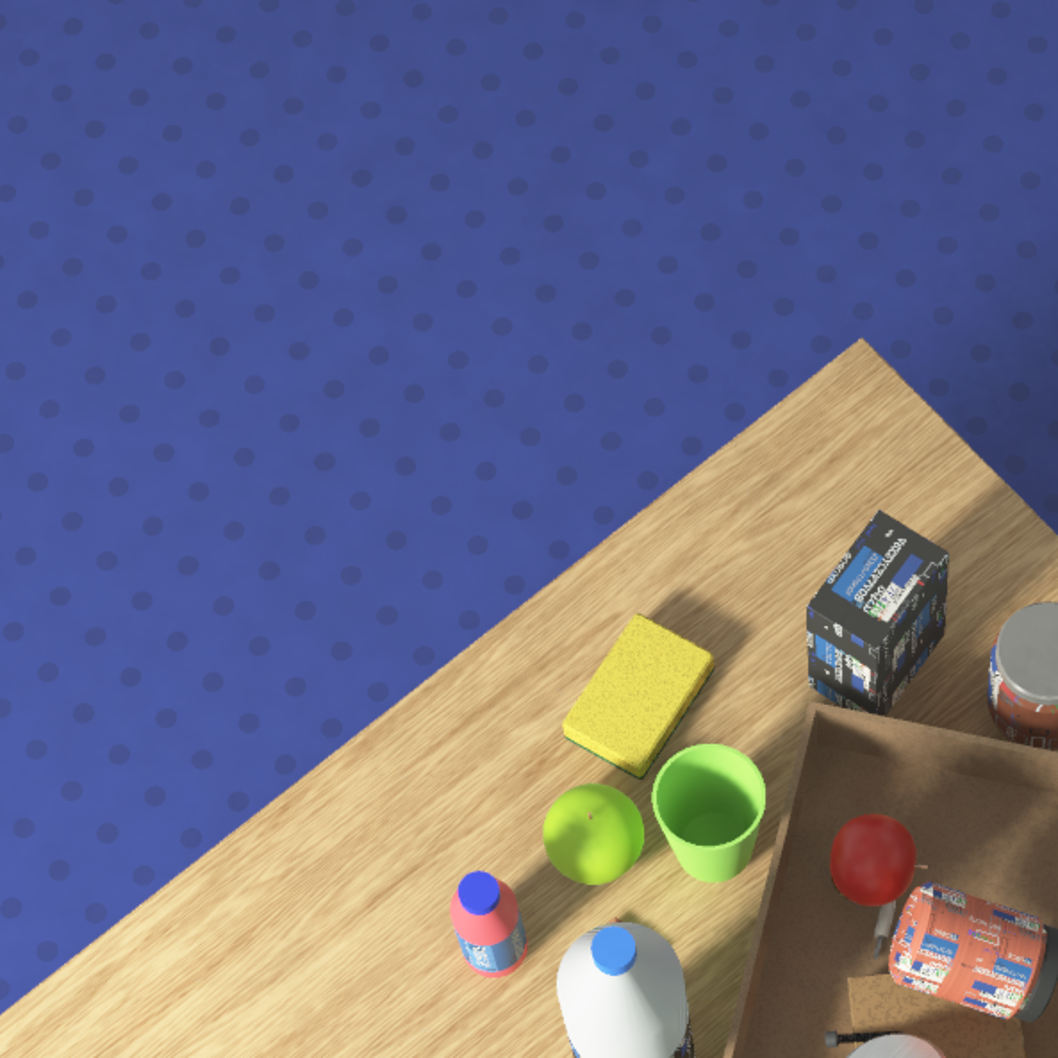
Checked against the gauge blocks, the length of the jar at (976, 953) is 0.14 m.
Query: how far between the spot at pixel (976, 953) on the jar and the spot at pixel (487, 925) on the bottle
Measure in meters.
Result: 0.42 m
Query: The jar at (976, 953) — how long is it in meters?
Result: 0.14 m
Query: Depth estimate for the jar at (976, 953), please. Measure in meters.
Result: 3.11 m
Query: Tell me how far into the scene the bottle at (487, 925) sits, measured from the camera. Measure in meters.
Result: 3.15 m
